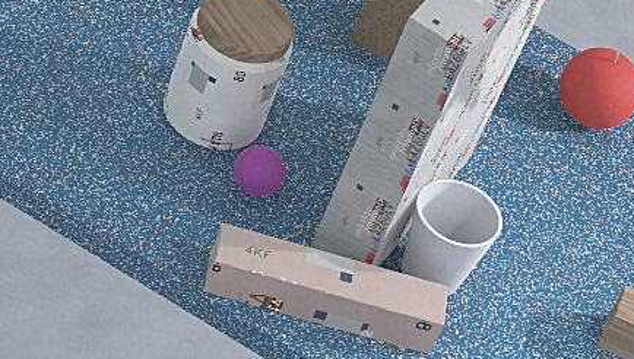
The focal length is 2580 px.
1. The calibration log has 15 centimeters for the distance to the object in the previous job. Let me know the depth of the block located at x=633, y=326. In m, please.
2.14
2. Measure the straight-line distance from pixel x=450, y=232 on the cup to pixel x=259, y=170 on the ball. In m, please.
0.17
